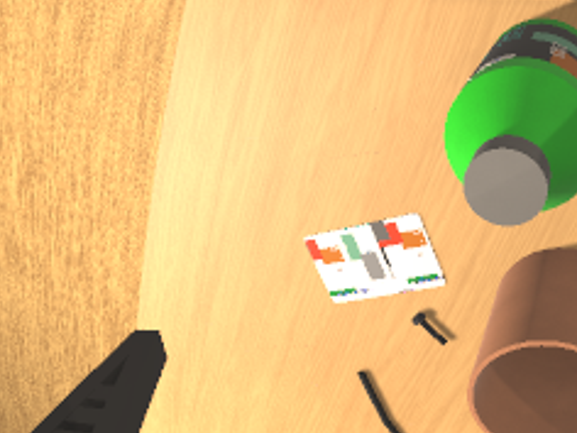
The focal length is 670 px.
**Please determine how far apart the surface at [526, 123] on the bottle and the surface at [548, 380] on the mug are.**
It comes to 22.6 centimeters.

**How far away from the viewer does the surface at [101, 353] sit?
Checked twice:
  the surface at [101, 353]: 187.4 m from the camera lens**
187.4 m can't be right. It looks like about 187.4 centimeters.

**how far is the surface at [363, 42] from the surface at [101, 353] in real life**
approx 168.9 centimeters

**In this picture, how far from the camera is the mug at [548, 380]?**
39.1 centimeters.

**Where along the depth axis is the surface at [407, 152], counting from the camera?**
Its depth is about 39 centimeters.

